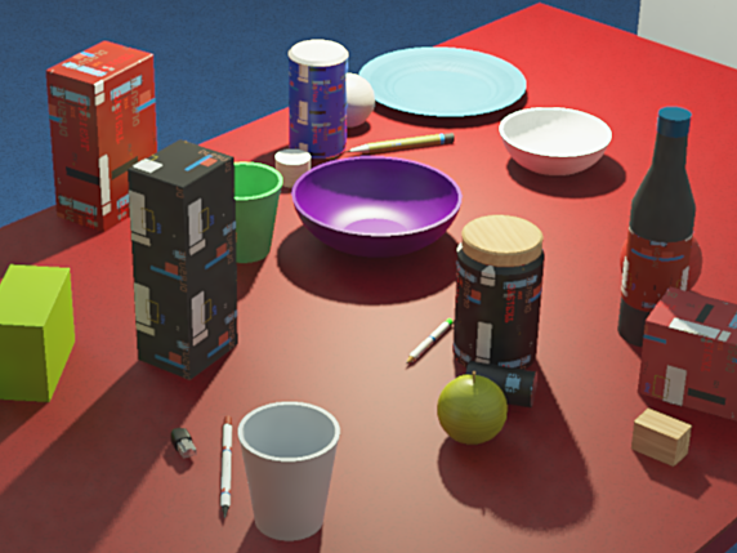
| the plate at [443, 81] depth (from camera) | 2.1 m |
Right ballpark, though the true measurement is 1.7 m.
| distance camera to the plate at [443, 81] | 1.7 m |
